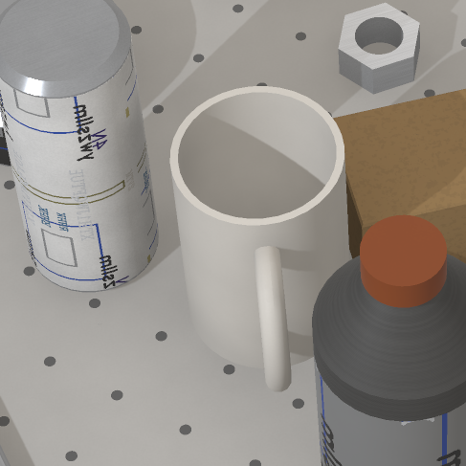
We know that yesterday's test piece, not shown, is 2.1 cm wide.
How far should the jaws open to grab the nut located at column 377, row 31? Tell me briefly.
Width-wise, the nut located at column 377, row 31 comes in at 3.4 cm.

